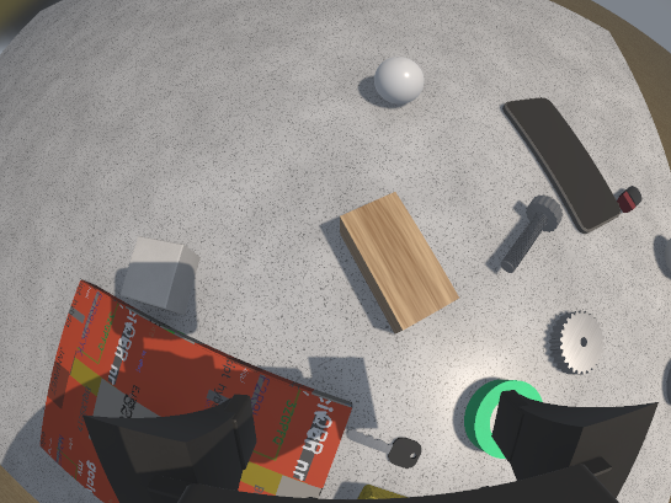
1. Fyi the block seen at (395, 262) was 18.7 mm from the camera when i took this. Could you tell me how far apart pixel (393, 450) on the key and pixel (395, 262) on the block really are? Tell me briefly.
Around 12cm.
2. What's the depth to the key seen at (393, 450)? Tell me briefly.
Close to 17.5cm.
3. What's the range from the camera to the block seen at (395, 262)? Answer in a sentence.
About 18.7cm, going by the photo. Is 18.7 mm a typo?
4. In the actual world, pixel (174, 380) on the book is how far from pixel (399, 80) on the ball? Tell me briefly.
Estimated: 27cm.
